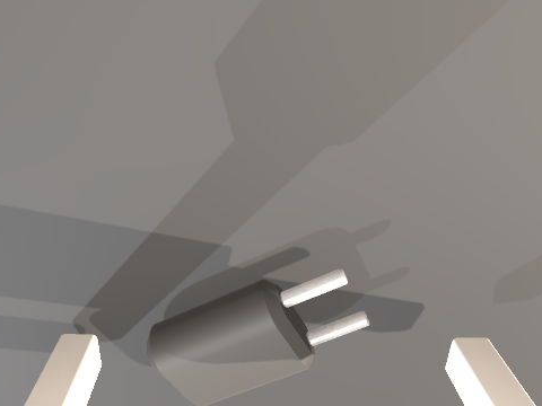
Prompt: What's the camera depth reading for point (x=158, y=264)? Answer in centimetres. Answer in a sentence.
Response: Along the camera's viewing axis, point (x=158, y=264) is 12.1 cm out.

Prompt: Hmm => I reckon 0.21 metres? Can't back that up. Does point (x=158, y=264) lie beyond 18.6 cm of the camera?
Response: no

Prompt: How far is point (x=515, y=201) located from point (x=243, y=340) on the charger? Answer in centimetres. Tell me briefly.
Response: Straight-line distance, point (x=243, y=340) on the charger to point (x=515, y=201): 8 cm.

